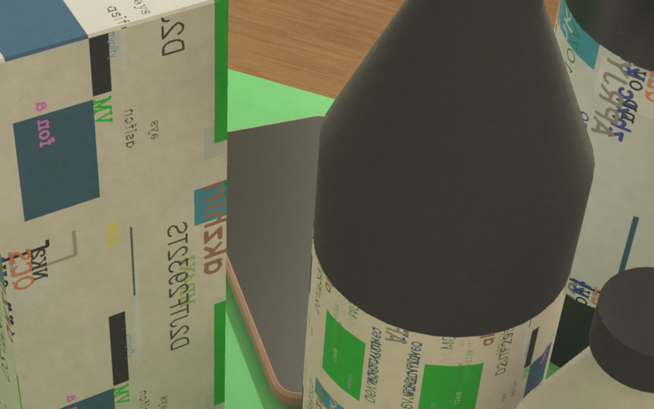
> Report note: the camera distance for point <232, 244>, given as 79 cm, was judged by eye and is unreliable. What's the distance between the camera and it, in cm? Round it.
Roughly 63 cm.
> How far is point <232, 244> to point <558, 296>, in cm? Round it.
Roughly 23 cm.
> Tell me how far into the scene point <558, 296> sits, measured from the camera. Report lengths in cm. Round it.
Roughly 43 cm.
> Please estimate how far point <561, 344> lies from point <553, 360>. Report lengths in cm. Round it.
Roughly 1 cm.
